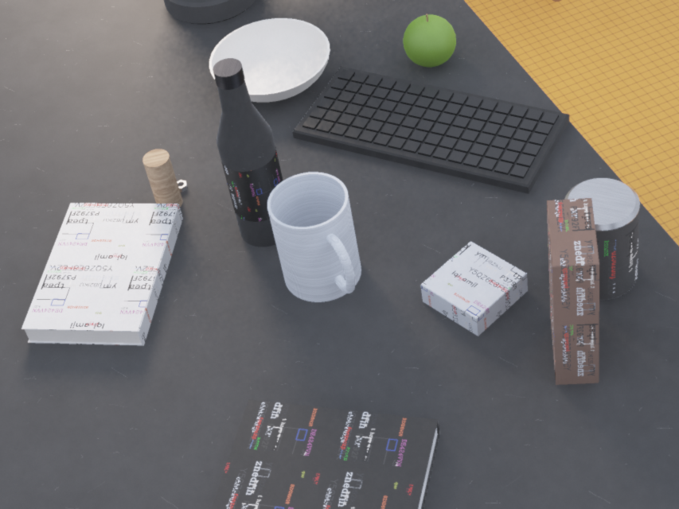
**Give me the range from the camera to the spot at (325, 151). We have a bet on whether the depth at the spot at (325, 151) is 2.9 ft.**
approximately 5.3 ft

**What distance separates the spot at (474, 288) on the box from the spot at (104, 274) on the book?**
approximately 1.3 ft

